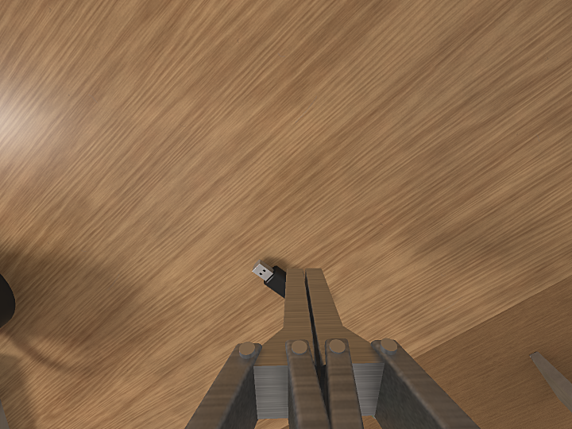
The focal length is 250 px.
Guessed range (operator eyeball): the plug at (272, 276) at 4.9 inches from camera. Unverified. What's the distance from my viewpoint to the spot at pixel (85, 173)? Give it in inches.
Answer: 6.1
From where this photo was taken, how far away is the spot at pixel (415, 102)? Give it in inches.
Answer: 5.5
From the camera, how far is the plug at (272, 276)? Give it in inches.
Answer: 6.6
